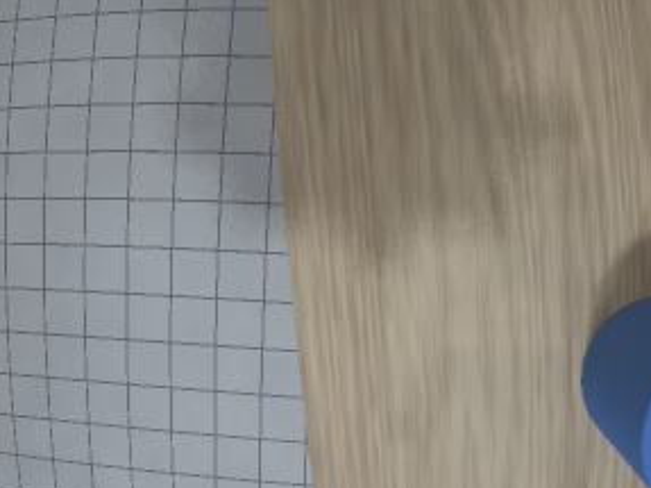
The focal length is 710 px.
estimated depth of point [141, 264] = 249 millimeters
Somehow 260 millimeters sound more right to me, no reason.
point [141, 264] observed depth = 249 millimeters
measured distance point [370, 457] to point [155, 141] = 137 millimeters
